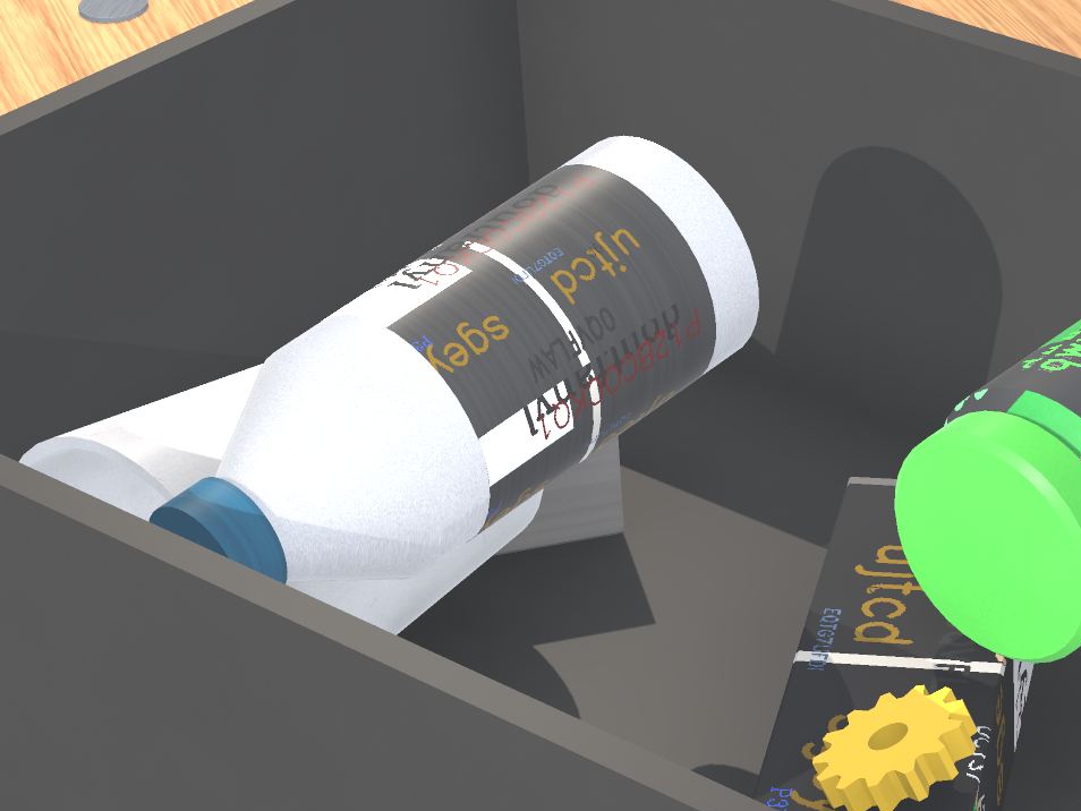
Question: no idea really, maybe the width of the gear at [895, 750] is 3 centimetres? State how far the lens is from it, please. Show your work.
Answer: Real size ≈ 3.5 cm
Endpoints: (821, 787), (969, 713)
Size in pixels = √((969 - 821)² + (787 - 713)²) = 165 px
Focal length ≈ 4210 px
Distance from the camera = focal length · real size / size in pixels = 4210 · 3.5 / 165 = 89.3 cm
